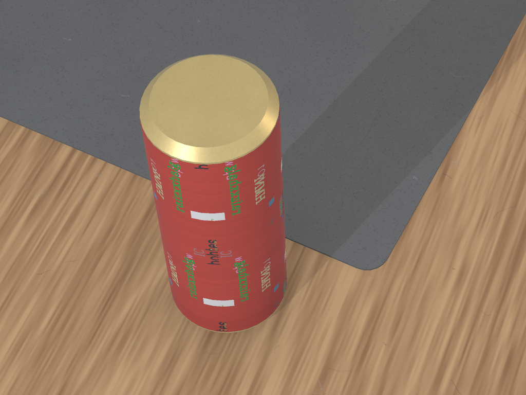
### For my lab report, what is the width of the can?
I'd estimate 52 mm.

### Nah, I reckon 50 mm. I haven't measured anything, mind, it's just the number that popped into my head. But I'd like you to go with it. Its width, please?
roughly 52 mm

